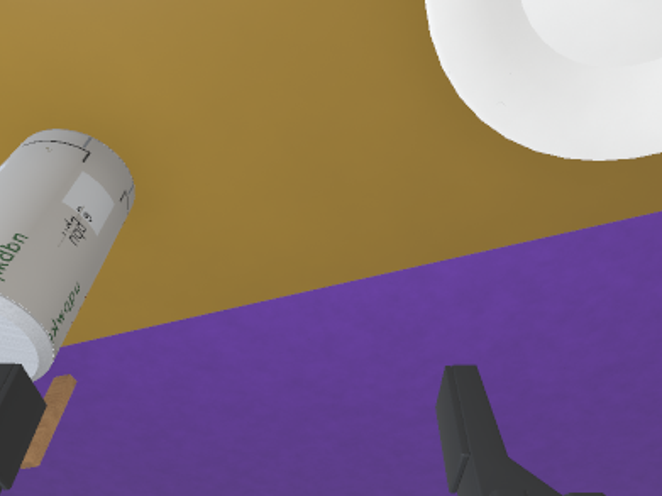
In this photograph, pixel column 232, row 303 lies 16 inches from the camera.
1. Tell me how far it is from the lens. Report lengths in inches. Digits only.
16
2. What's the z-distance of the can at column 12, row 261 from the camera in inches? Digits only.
9.1
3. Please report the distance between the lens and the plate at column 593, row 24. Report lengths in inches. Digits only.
10.5
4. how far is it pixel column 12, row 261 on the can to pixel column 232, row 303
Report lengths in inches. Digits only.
7.4
